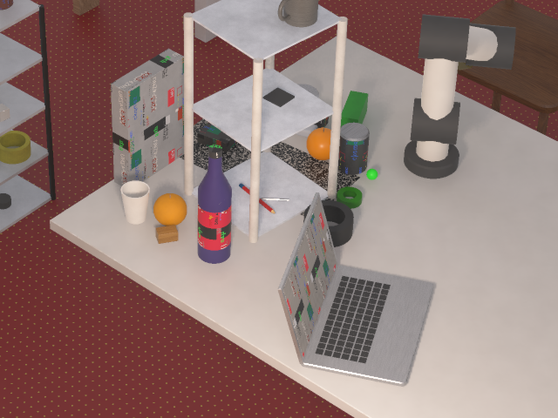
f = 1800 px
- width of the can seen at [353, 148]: 0.07 metres
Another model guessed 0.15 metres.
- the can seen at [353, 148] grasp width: 0.07 metres
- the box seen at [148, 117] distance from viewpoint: 4.23 metres
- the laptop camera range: 3.97 metres
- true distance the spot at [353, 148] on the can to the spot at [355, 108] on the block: 0.21 metres
